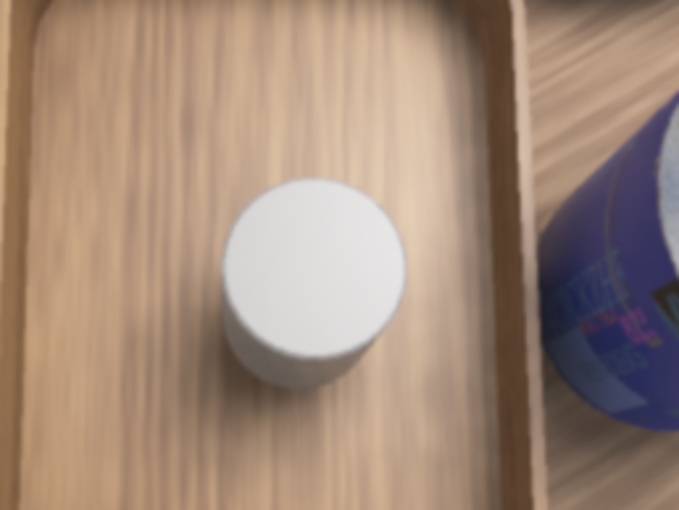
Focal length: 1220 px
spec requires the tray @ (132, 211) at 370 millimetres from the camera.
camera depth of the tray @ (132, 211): 321 millimetres
